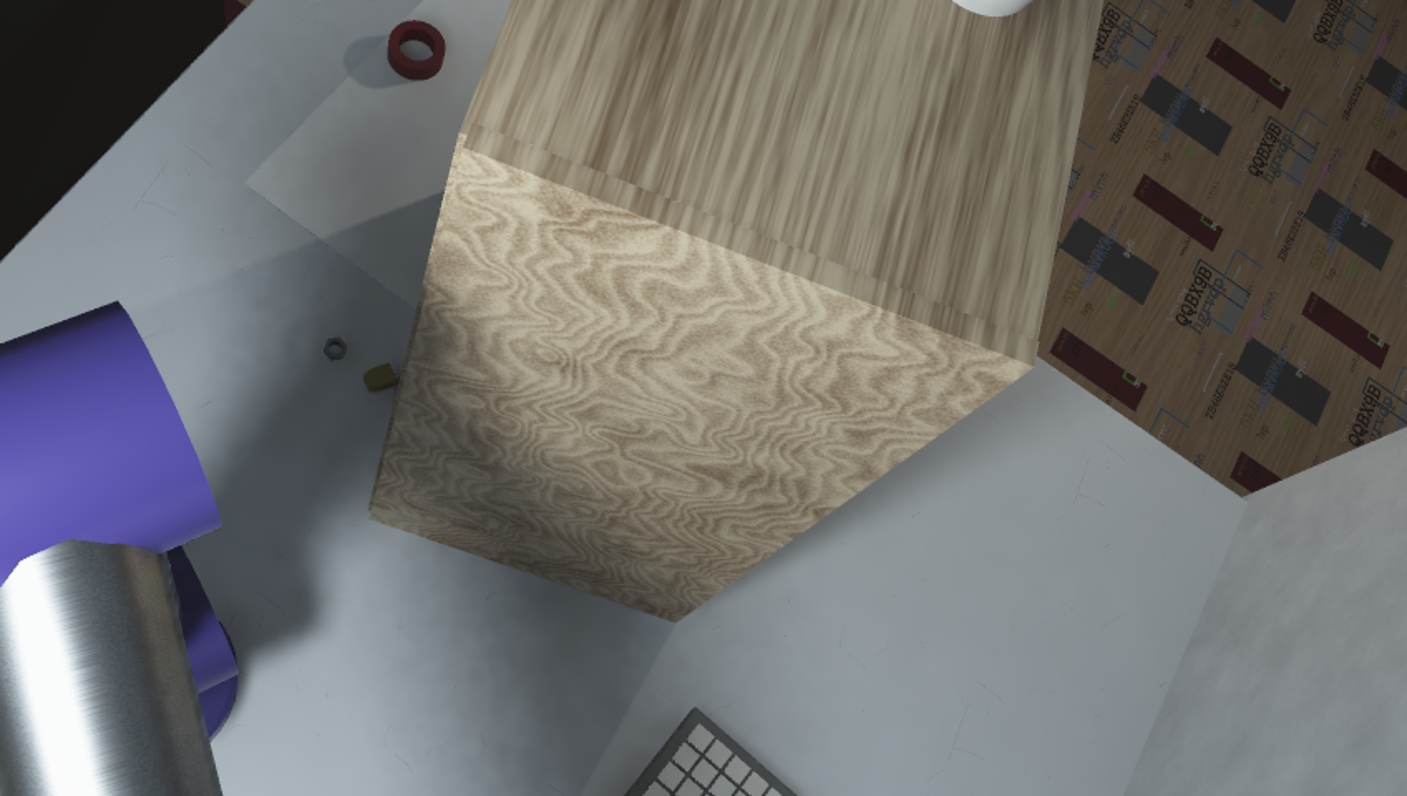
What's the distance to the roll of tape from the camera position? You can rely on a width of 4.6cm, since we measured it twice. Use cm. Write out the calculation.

Physical span = 4.6 cm (your figure)
Edges: (389, 45), (443, 55)
Apparent span = √((443 − 389)² + (55 − 45)²) = 55 px
Focal length ≈ 1450 px
Depth = focal length × physical span / apparent span = 1450 × 4.6 / 55 = 121.3 cm
